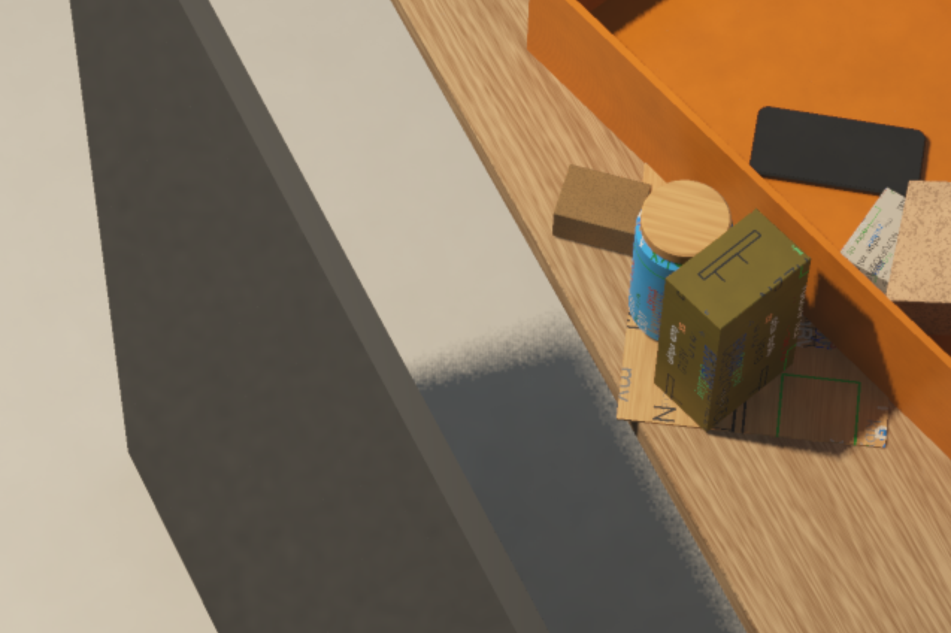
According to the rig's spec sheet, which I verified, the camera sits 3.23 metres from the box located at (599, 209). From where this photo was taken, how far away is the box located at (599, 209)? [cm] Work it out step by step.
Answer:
Distance from the camera = 323.0 cm (your figure)
No estimate is needed, so the answer is 323.0 cm.
